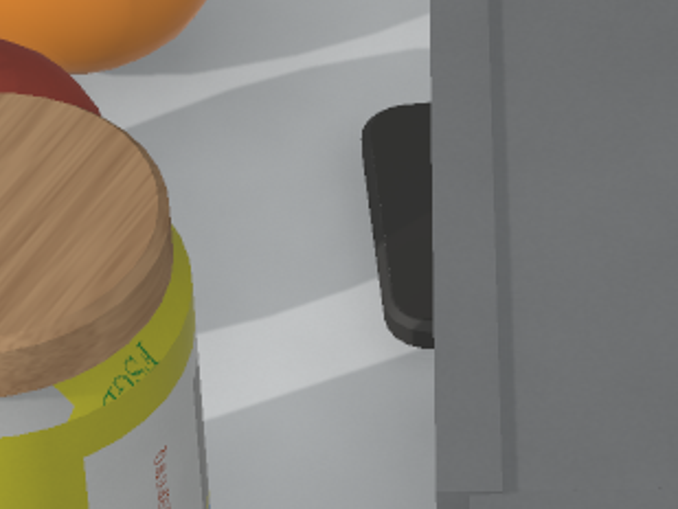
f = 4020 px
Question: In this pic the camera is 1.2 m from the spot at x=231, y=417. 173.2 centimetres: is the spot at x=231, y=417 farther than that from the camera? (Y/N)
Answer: N.

